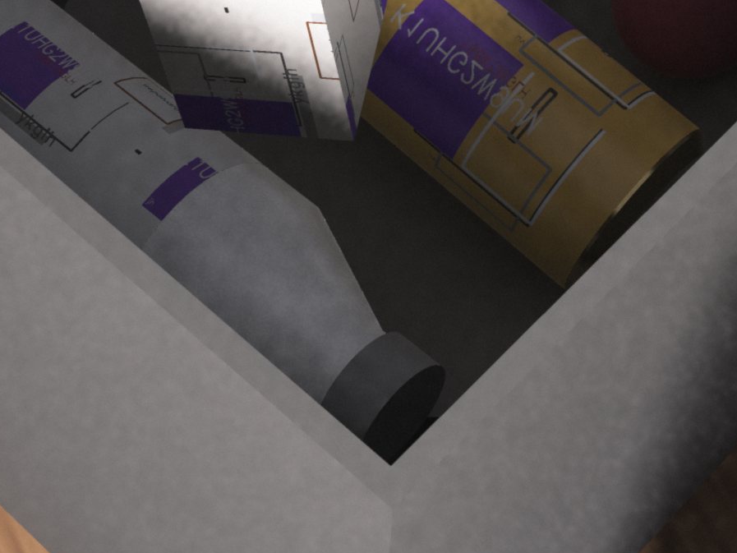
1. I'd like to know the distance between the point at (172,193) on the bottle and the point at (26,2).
around 0.07 meters
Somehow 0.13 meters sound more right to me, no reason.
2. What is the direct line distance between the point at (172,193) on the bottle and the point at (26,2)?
around 0.07 meters
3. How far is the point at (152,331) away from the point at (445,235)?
around 0.25 meters
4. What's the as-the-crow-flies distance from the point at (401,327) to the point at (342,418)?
around 0.08 meters
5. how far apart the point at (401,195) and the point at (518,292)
around 0.04 meters
